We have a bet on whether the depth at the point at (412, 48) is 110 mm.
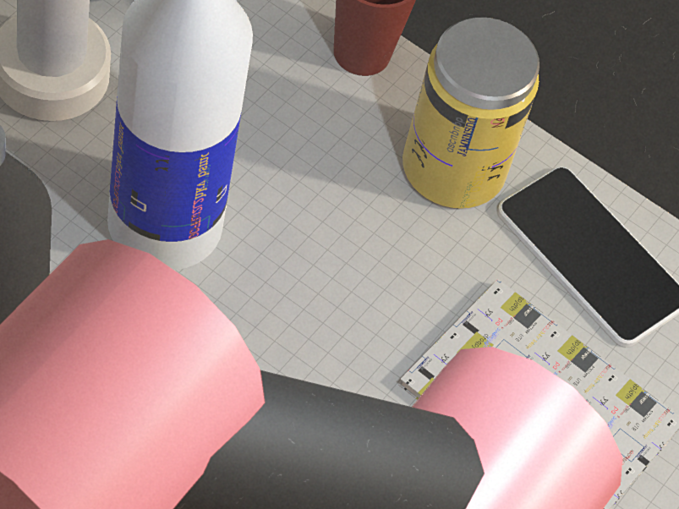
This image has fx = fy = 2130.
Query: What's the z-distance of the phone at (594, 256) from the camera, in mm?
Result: 1652 mm.
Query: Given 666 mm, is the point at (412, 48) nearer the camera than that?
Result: No.
